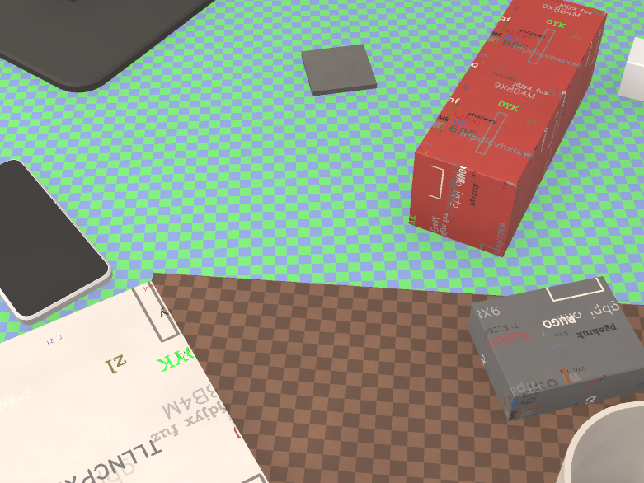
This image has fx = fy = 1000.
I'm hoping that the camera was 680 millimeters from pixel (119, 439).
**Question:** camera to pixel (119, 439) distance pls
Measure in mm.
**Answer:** Around 567 millimeters.

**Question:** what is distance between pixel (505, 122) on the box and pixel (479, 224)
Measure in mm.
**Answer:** Around 70 millimeters.

